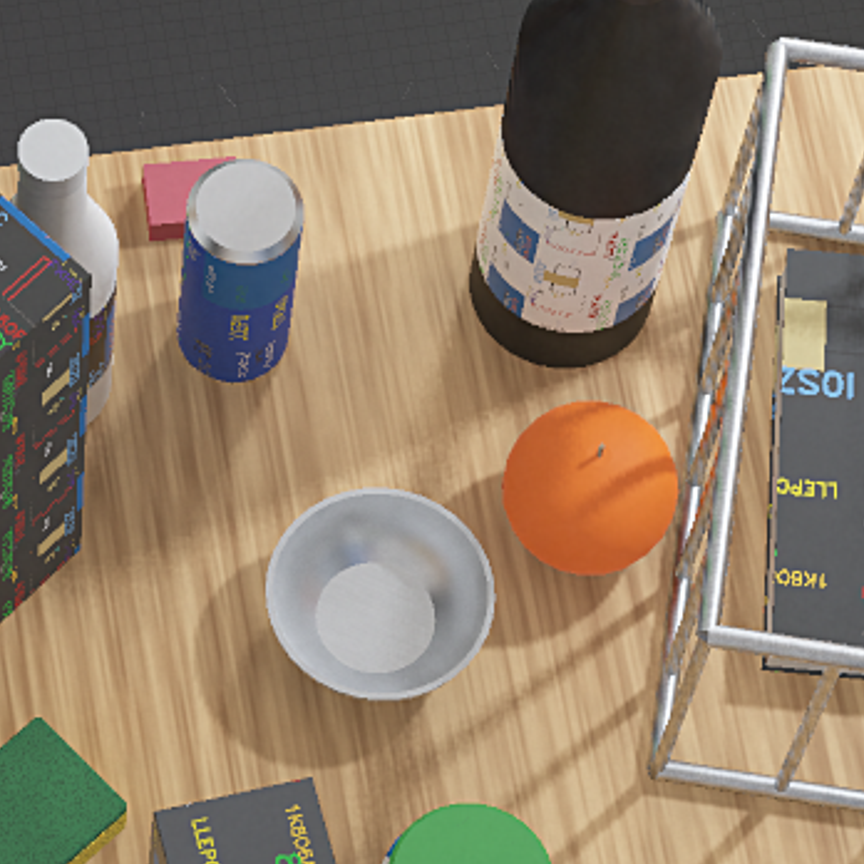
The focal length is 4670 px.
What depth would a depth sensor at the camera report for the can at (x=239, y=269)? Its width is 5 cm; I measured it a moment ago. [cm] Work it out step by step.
Actual size = 5.0 cm (from the question)
Endpoints: (183, 265), (294, 276)
Size in pixels = √((294 − 183)² + (276 − 265)²) = 112 px
Distance from the camera = focal length × actual size / size in pixels = 4670 × 5.0 / 112 = 208.5 cm
